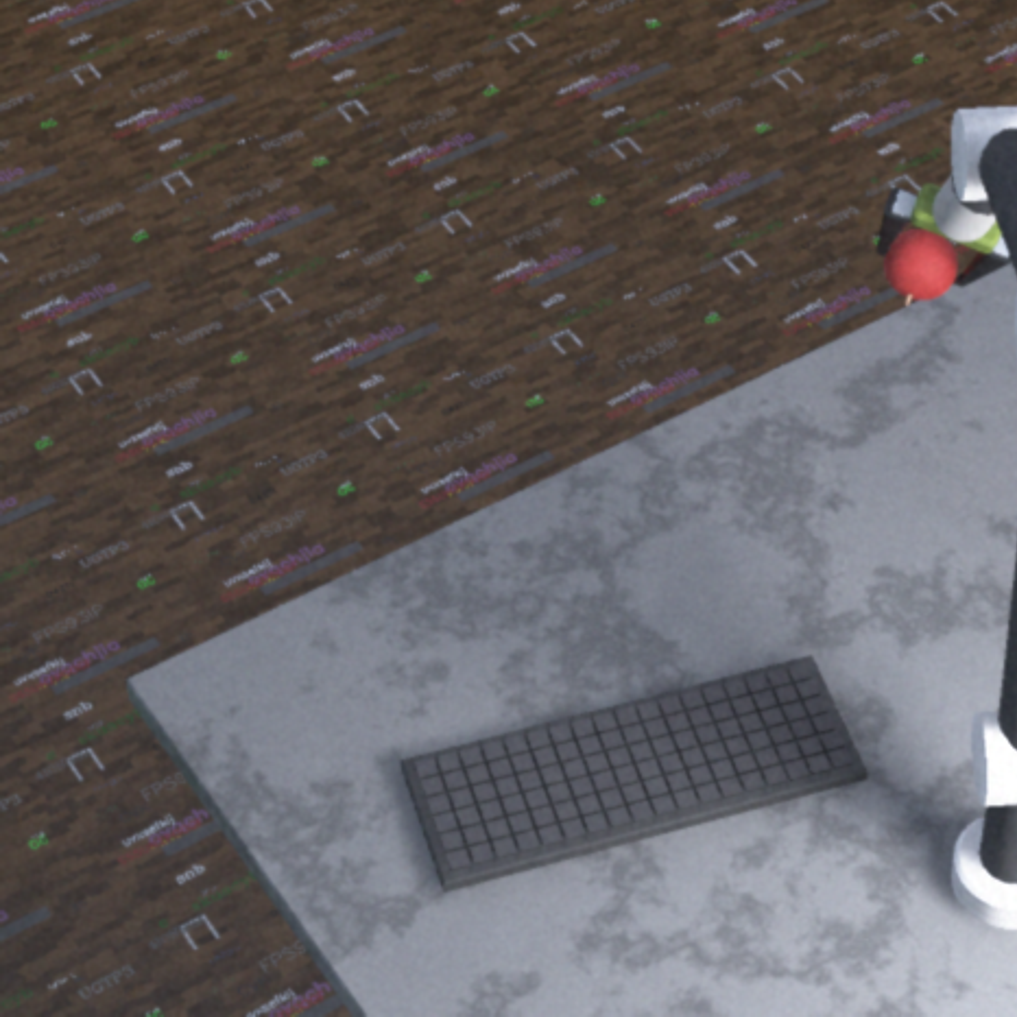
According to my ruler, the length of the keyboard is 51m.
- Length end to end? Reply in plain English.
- 51m can't be right. It looks like about 0.36m.
